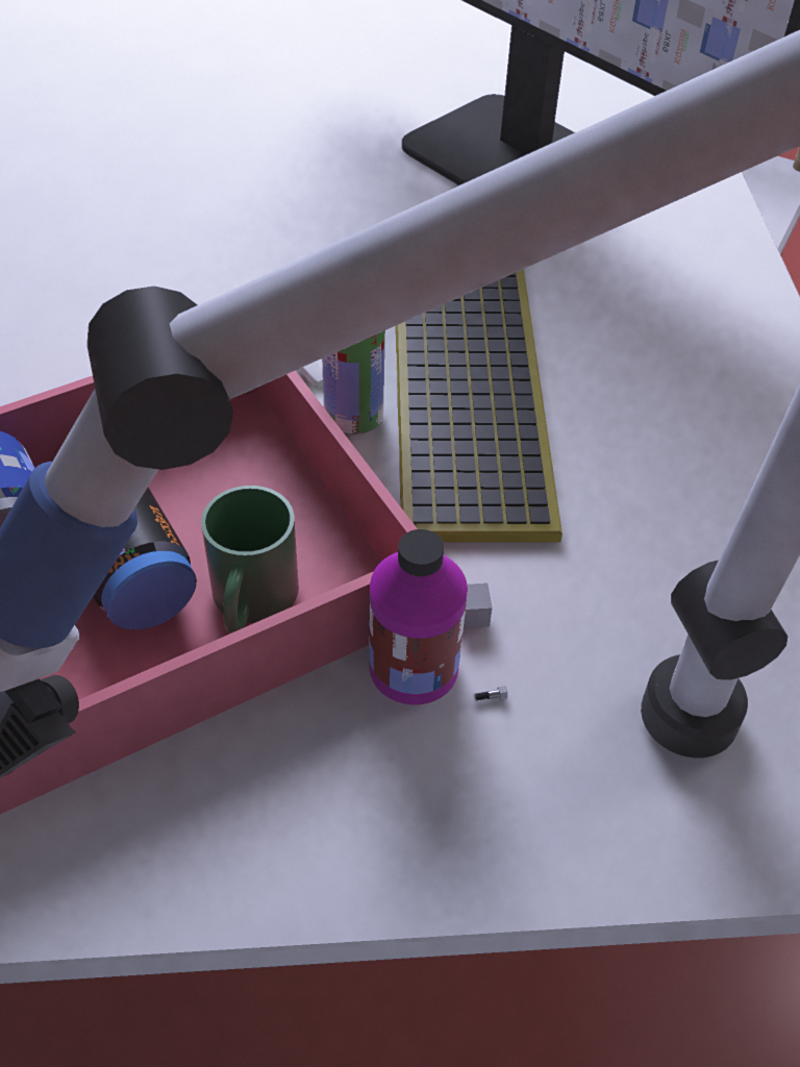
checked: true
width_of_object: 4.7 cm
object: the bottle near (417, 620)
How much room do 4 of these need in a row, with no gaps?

18.8 cm.

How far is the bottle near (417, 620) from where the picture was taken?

Approximately 57.2 cm.

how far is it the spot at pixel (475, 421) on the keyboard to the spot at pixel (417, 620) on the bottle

Approximately 21.7 cm.

